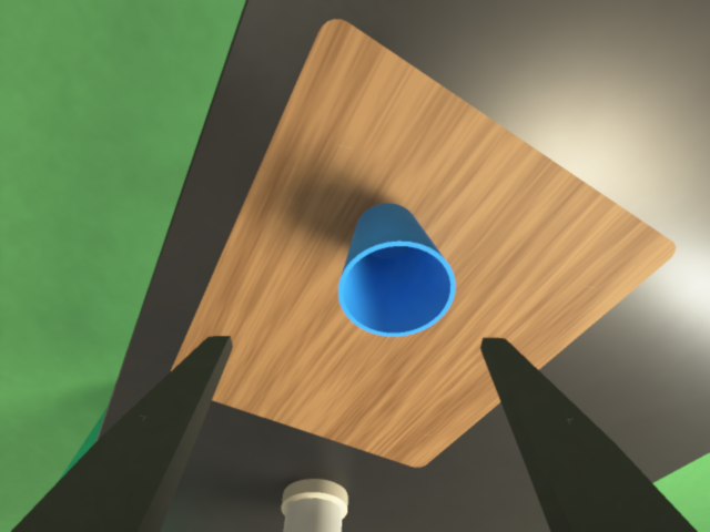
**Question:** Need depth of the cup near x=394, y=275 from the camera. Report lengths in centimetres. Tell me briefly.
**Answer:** The distance from the camera to the cup near x=394, y=275 is 29.2 cm.

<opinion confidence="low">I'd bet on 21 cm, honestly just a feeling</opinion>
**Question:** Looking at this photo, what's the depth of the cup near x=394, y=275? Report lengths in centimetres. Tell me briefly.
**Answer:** The depth of the cup near x=394, y=275 is 29.2 cm.

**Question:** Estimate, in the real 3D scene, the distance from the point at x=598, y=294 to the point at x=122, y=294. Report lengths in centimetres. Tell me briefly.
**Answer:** Straight-line distance, the point at x=598, y=294 to the point at x=122, y=294: 162.9 cm.

